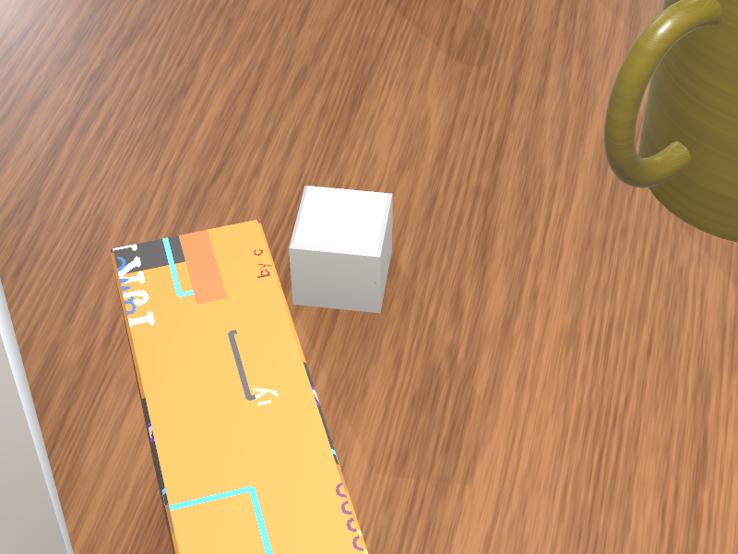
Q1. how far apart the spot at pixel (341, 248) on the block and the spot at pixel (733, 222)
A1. roughly 5.5 inches

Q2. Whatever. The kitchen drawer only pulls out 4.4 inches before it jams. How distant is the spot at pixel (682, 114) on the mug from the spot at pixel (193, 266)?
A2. Roughly 7.7 inches in a straight line.

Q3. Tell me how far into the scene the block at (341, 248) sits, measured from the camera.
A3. Around 17.6 inches.

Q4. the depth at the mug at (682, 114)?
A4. Approximately 18.5 inches.

